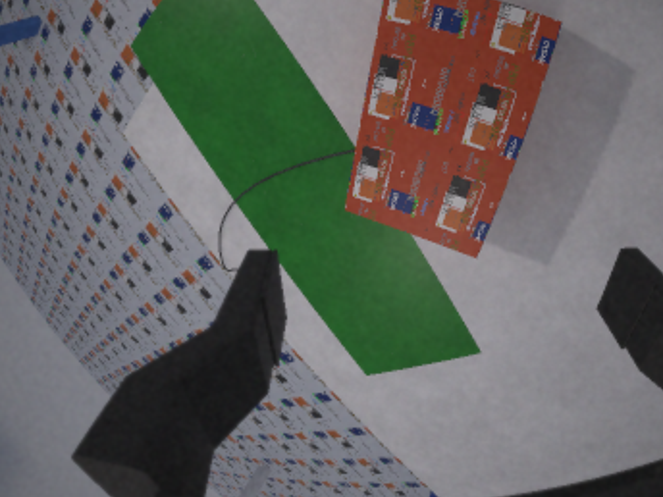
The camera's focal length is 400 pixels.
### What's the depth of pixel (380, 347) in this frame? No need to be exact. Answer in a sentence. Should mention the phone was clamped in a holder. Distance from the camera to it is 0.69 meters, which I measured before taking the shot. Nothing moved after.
Pixel (380, 347) has a depth from the camera of 0.69 meters.

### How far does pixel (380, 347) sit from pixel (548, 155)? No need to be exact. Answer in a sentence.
Pixel (548, 155) and pixel (380, 347) are 0.43 meters apart.

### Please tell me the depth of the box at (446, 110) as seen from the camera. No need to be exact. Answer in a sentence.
In camera coordinates, the box at (446, 110) has a depth of 0.35 meters.

